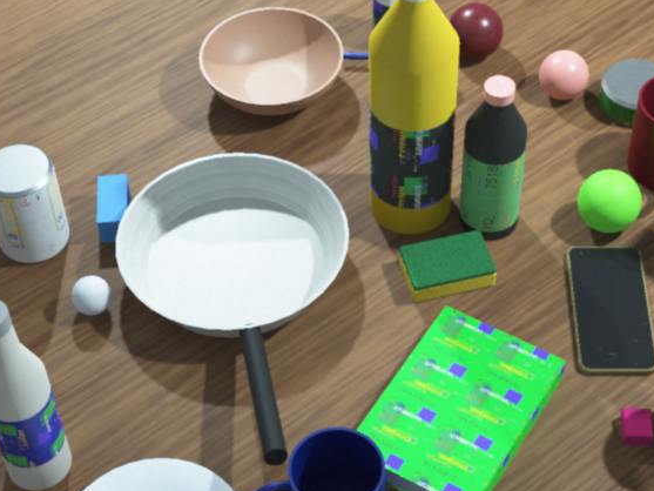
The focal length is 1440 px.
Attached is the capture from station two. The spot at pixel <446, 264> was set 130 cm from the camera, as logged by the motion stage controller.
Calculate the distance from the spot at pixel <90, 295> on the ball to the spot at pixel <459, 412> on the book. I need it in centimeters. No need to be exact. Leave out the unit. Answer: 34
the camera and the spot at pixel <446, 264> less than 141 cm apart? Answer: yes
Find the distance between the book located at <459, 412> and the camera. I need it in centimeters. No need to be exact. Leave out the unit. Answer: 119
